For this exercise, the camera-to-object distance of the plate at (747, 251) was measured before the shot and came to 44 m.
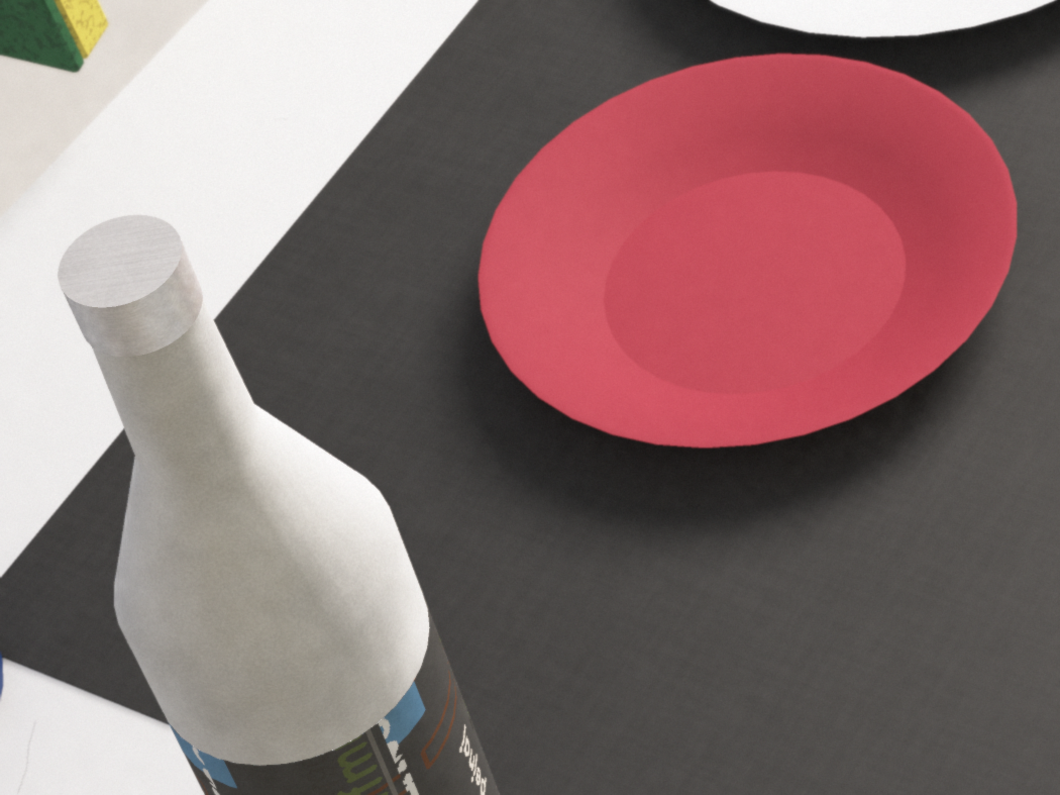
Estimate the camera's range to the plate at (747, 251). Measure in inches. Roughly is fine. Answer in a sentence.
44 m can't be right. It looks like about 44in.
